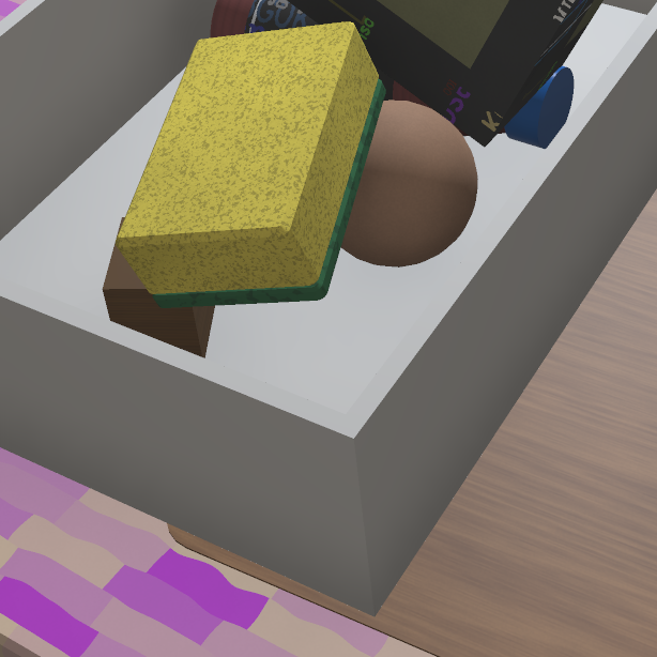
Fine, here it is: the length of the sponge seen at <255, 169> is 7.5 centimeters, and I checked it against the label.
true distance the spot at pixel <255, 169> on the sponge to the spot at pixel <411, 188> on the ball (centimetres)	4.8
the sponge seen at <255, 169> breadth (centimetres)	5.1
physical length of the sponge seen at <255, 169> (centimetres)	7.5
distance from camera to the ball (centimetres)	40.7
